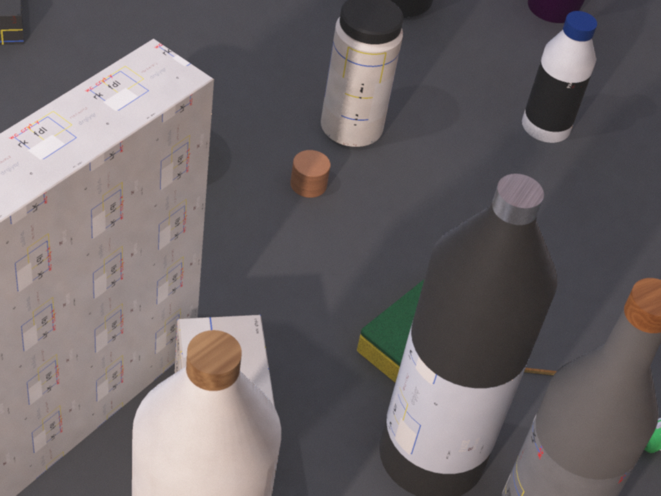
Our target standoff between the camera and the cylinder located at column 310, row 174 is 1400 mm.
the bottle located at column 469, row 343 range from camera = 862 mm.
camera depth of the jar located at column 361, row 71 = 1185 mm.
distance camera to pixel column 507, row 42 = 1404 mm.
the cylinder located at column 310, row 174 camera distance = 1192 mm.
